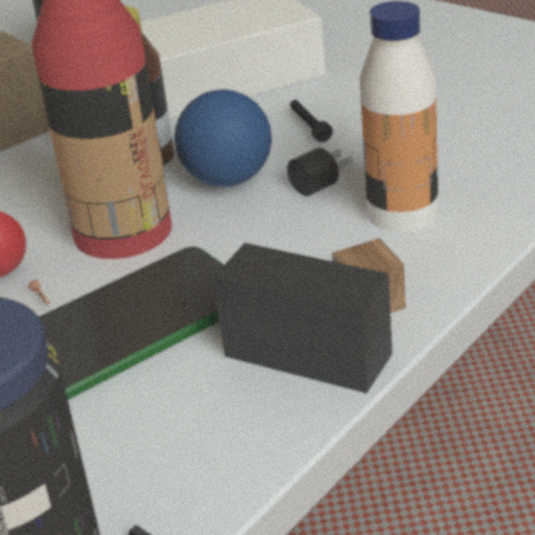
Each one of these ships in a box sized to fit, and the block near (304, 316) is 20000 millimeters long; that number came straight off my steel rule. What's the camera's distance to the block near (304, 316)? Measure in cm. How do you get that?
20000 millimeters can't be right, so I'll go by the picture.
True span ≈ 9.6 cm
Edges: (217, 298), (391, 336)
Span in pixels = √((391 − 217)² + (336 − 298)²) = 178 px
Focal length ≈ 1190 px
Distance = focal length × true span ÷ span in pixels = 1190 × 9.6 ÷ 178 = 64.2 cm
